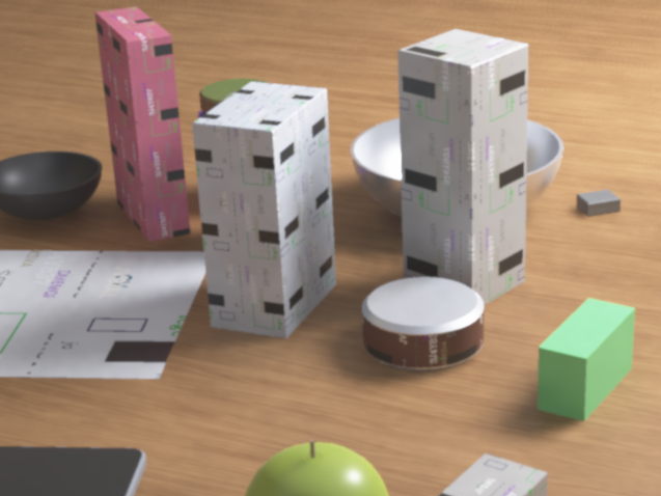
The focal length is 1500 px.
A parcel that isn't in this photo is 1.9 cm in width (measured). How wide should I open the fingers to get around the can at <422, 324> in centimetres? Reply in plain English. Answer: The width across the can at <422, 324> works out to 8.3cm.
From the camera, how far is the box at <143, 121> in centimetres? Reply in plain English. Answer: The distance from the camera to the box at <143, 121> is 119.2cm.
